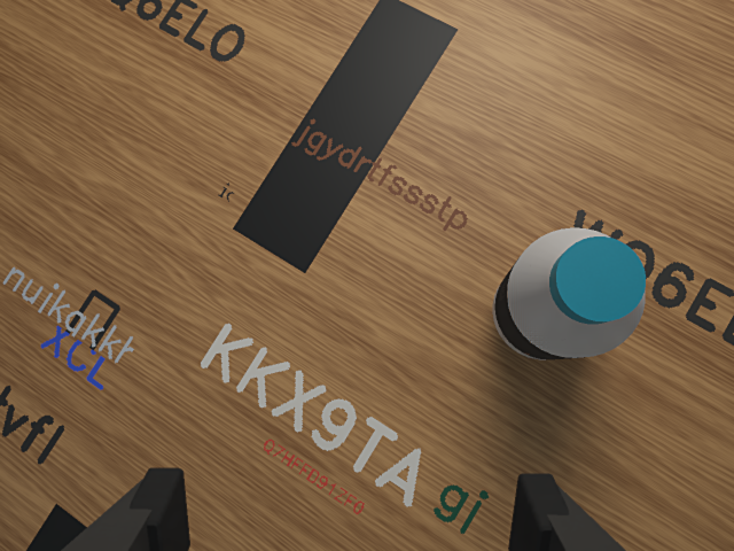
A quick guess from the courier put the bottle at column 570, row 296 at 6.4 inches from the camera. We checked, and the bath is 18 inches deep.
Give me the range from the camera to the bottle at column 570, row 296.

Depth: 8 inches.

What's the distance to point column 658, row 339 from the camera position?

Its depth is about 12 inches.

